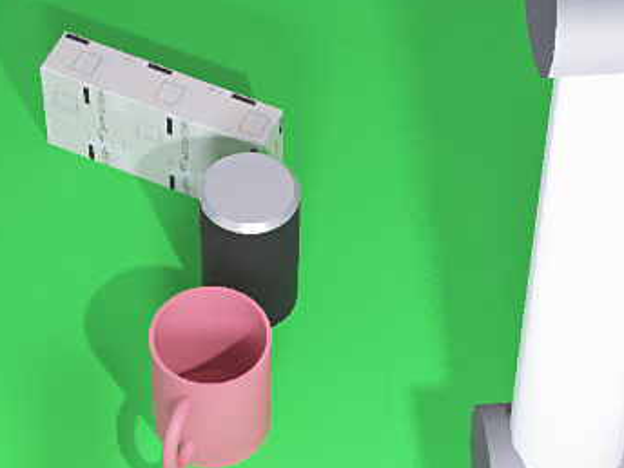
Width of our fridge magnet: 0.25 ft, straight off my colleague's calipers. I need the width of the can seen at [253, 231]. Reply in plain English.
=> I'd put it at 0.2 ft.
